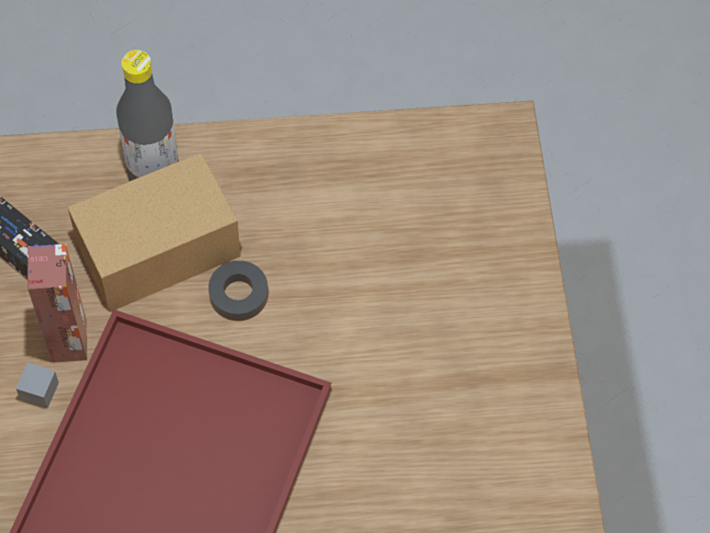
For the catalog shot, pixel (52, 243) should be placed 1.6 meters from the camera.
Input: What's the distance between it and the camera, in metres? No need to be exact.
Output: 1.9 meters or so.
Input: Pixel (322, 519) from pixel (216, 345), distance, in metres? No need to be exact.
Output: Close to 0.2 meters.
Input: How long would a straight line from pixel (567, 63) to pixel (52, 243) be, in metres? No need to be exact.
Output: I get 1.5 meters.
